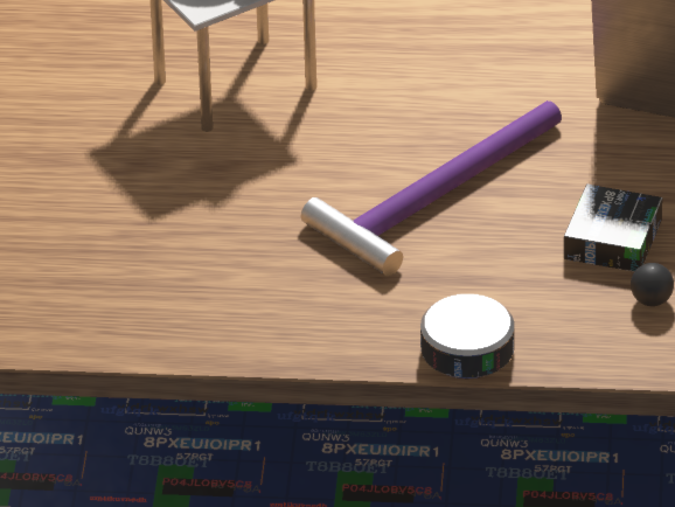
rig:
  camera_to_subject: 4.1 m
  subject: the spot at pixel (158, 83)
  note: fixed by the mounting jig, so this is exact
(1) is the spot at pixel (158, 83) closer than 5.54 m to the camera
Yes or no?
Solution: Yes.
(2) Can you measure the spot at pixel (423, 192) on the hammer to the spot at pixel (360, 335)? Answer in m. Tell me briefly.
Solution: 0.16 m
